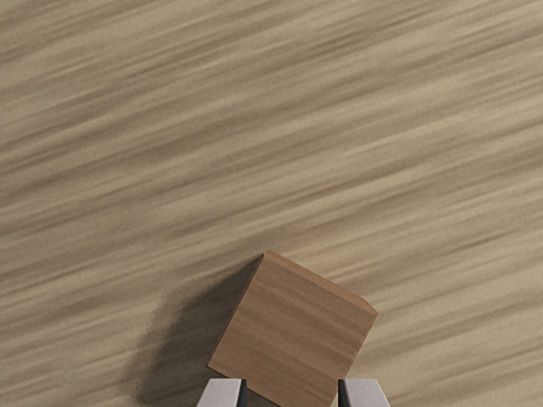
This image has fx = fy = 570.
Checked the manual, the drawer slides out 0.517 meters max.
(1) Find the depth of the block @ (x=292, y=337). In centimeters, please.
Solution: ~22 cm
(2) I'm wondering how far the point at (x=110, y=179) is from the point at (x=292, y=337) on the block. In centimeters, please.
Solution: ~12.4 cm
